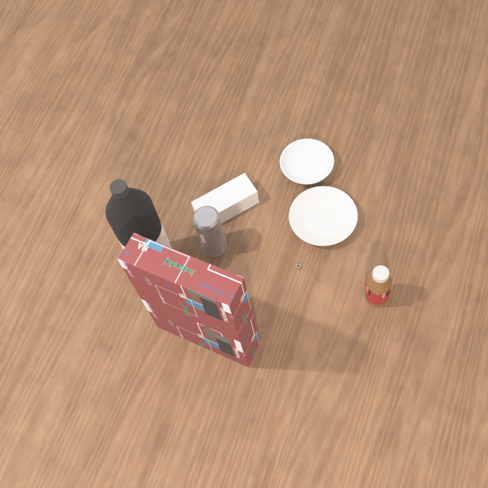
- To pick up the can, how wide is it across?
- About 2 inches
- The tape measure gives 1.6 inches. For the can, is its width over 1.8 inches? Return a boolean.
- False
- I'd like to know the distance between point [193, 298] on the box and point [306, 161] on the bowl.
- About 17.1 inches
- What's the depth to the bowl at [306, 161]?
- About 49.1 inches
